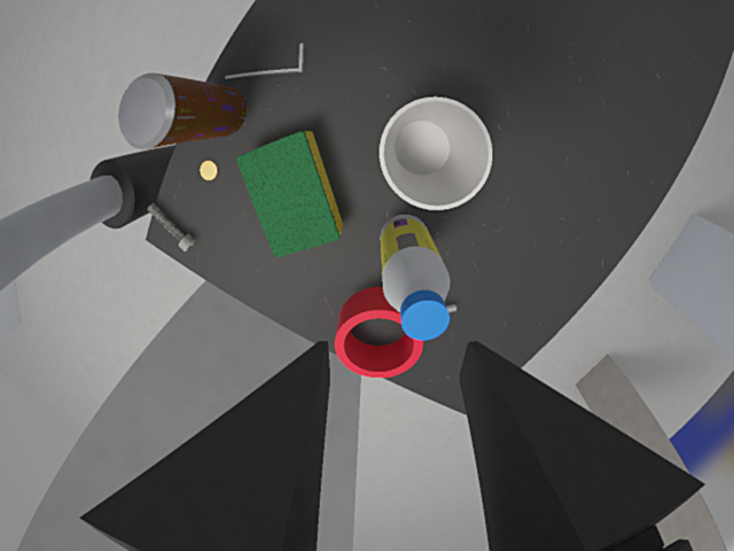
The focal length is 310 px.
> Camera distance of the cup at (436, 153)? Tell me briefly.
The camera sees the cup at (436, 153) at a depth of 28.1cm.
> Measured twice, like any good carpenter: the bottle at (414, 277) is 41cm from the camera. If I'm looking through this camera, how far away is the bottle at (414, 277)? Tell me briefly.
The distance between the lens and the bottle at (414, 277) is 41cm.
